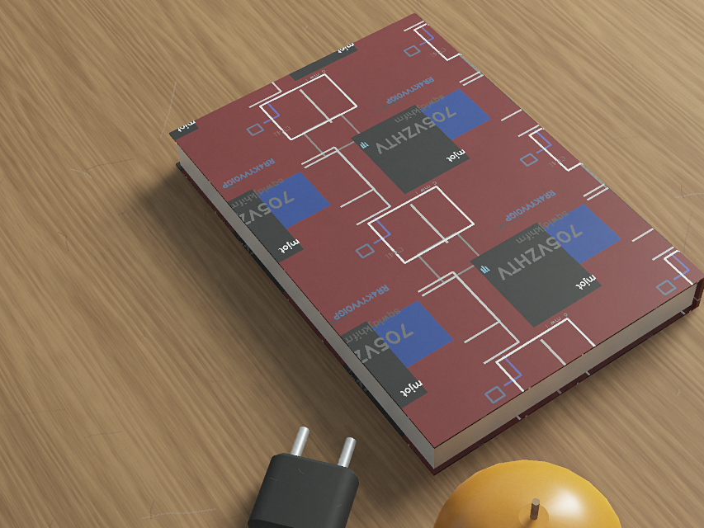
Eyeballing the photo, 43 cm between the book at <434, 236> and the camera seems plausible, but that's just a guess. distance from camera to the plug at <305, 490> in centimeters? 48.3 cm
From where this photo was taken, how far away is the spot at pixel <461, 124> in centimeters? 59 cm
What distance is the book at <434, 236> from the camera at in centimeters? 54.9 cm
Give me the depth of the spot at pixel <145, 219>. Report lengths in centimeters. 59 cm
